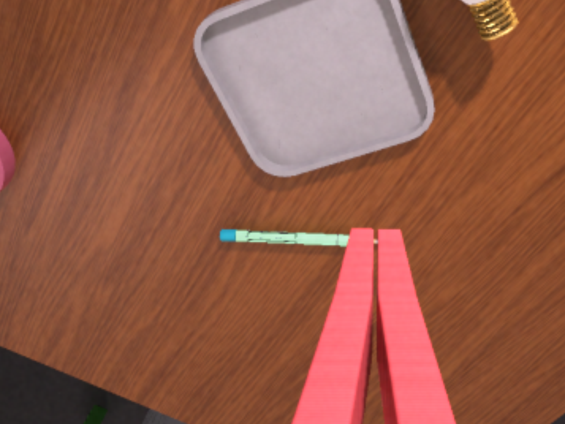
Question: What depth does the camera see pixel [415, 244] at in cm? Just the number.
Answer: 52

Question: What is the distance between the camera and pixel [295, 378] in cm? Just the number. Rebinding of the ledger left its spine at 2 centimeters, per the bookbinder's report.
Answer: 64

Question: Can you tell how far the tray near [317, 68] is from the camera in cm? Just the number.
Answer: 44

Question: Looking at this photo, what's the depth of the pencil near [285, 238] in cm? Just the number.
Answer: 53

